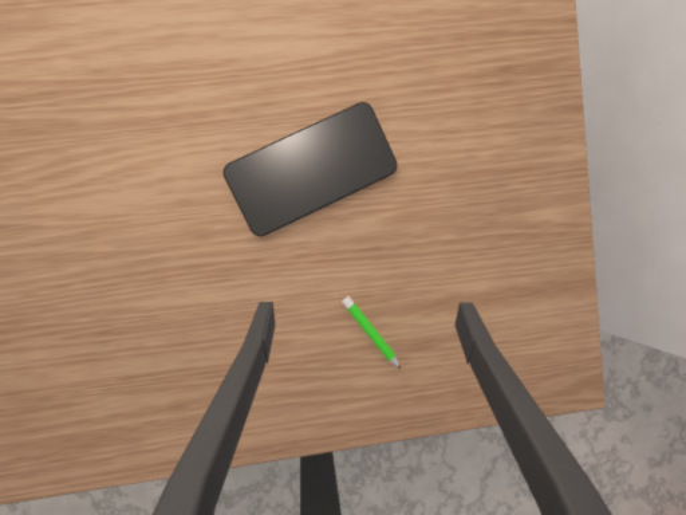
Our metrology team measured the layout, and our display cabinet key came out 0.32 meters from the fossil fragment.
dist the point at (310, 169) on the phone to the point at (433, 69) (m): 0.163
